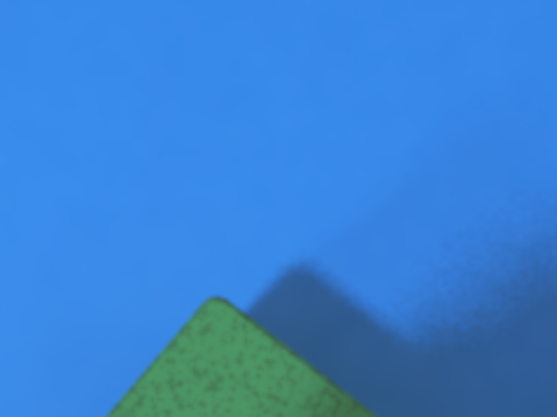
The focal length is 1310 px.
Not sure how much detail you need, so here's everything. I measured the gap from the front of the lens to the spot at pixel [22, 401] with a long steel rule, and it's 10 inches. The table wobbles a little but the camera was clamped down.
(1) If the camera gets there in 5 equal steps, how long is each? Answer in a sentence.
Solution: That comes to 2 inches.
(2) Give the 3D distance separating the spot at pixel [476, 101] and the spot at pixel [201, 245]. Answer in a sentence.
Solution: I get 2.6 inches.
